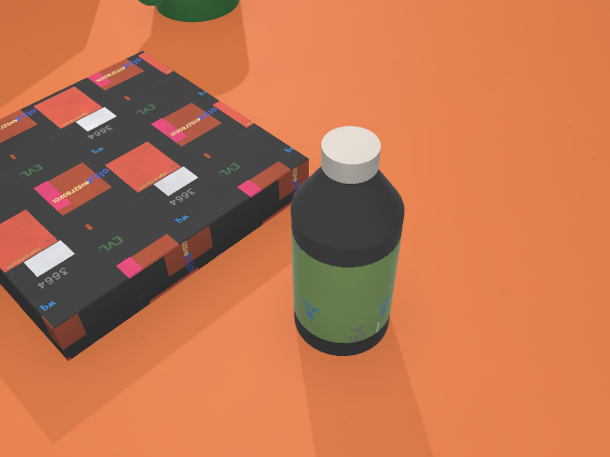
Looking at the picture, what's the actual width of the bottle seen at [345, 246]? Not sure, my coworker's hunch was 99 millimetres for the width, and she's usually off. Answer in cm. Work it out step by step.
Distance ≈ 37.3 cm
Edges: (292, 240), (400, 240)
Apparent size = 400 − 292 = 108 px
Focal length ≈ 680 px
Real size = distance × apparent size ÷ focal length = 37.3 × 108 ÷ 680 = 5.9 cm
